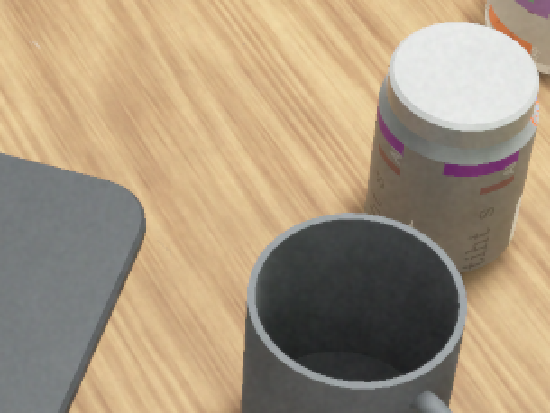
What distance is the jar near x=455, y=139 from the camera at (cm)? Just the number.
79.4
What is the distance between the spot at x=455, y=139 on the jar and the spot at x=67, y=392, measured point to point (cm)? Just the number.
19.3
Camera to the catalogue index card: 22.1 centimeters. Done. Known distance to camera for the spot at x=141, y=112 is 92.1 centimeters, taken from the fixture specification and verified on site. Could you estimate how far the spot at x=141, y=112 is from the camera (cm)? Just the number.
92.1
